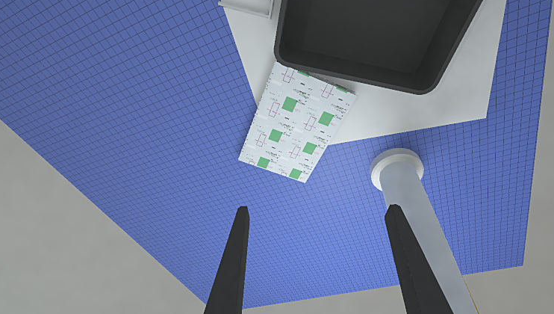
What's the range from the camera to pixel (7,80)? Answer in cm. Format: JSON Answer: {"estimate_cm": 48.9}
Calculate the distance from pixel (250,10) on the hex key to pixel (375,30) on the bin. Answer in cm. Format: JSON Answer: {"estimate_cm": 16.7}
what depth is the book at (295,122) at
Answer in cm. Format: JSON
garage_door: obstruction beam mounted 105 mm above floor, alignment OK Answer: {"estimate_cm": 47.2}
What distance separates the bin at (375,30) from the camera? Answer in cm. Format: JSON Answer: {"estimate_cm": 38.9}
